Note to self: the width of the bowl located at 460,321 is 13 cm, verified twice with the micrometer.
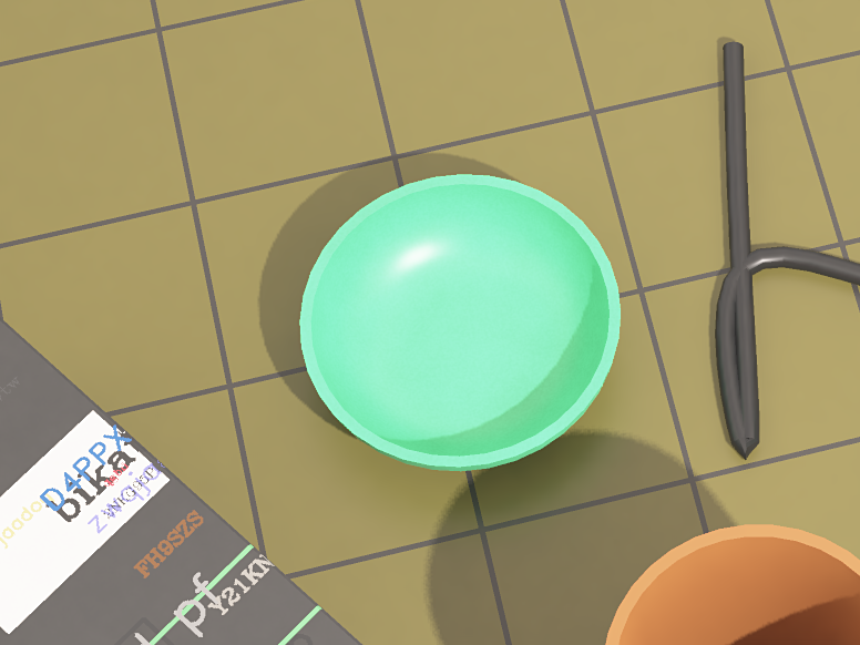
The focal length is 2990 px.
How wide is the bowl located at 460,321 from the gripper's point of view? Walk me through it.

Real span = 13.0 cm (from the question)
No estimate is needed, so the answer is 13.0 cm.
